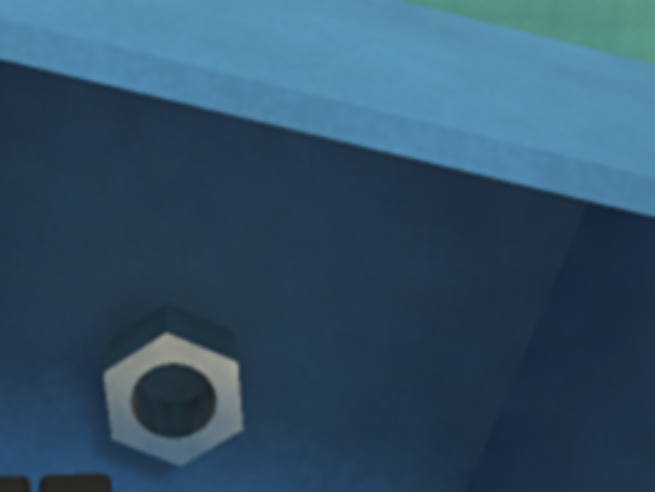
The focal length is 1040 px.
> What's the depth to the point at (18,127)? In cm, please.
14.1 centimeters
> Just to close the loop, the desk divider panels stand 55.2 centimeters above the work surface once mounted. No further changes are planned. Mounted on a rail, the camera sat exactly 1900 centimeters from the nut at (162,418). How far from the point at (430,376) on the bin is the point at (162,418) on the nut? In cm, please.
4.2 centimeters
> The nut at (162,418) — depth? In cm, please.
1900 centimeters can't be right. It looks like about 15.6 centimeters.
